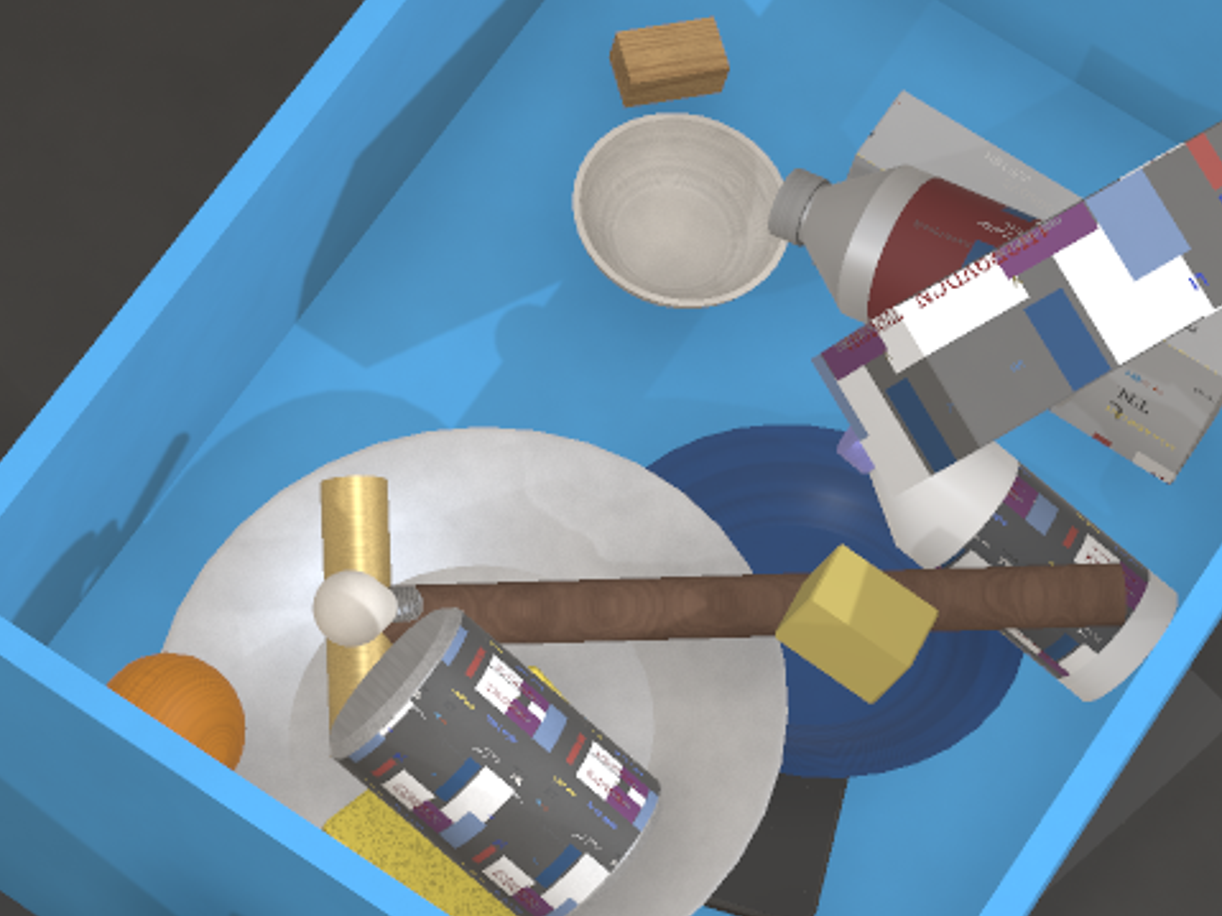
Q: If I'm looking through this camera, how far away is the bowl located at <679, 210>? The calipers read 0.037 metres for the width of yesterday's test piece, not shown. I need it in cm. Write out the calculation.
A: True size: about 8.7 cm
Edge pixels: (574, 219), (772, 203)
Size in the image = sqrt((772 - 574)^2 + (219 - 203)^2) = 199 px
Focal length: about 5220 px
Depth = focal length * true size / size in the image = 5220 * 8.7 / 199 = 228.2 cm
